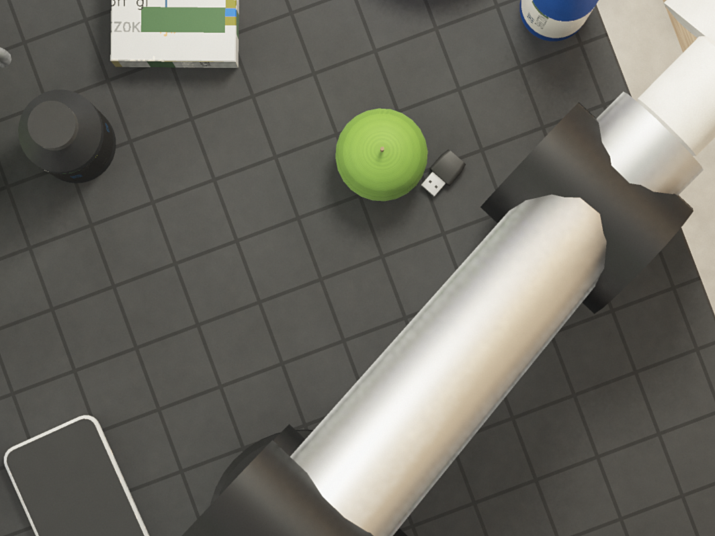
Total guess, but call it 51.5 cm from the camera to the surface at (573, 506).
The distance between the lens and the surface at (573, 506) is 131.7 cm.
